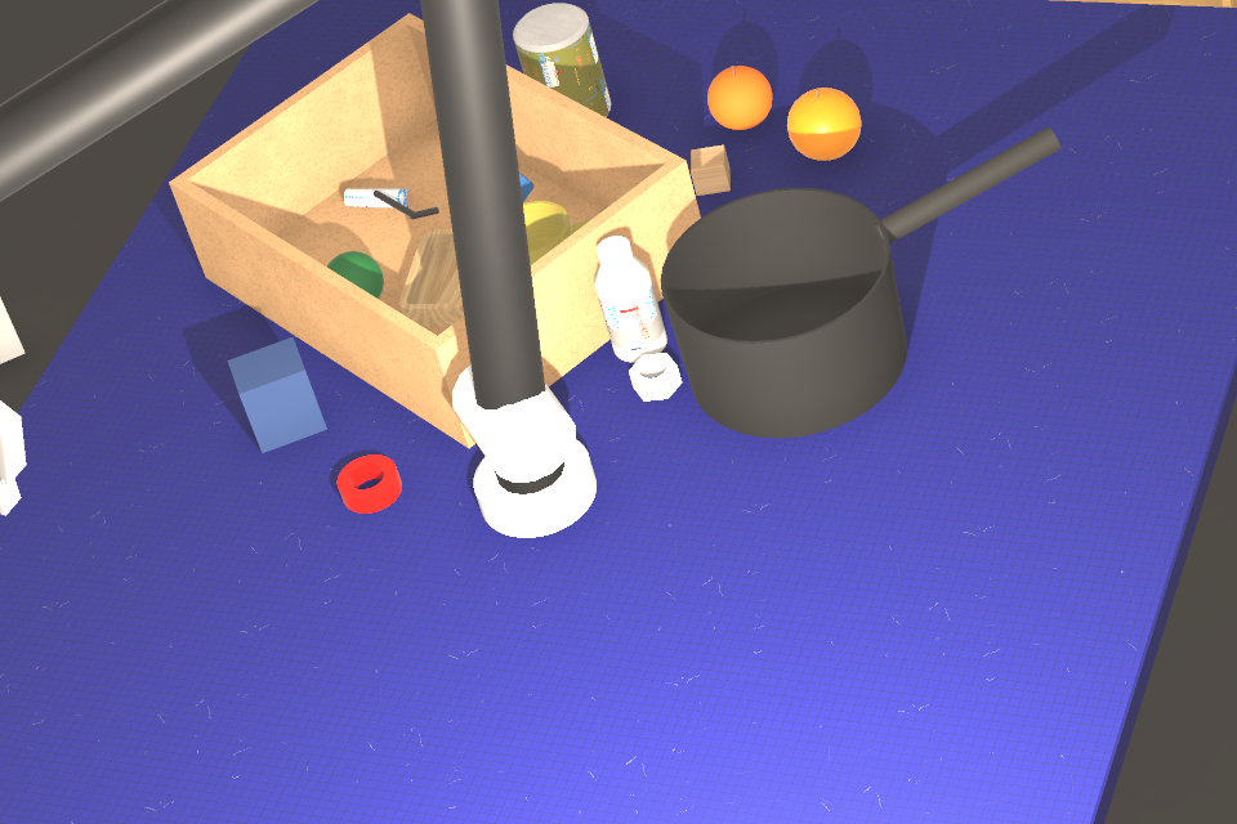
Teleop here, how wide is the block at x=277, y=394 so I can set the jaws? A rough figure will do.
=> ~6 cm
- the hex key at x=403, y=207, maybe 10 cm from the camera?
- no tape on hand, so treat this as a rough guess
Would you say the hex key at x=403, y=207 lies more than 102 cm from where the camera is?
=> yes
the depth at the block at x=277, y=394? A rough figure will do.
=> ~310 cm
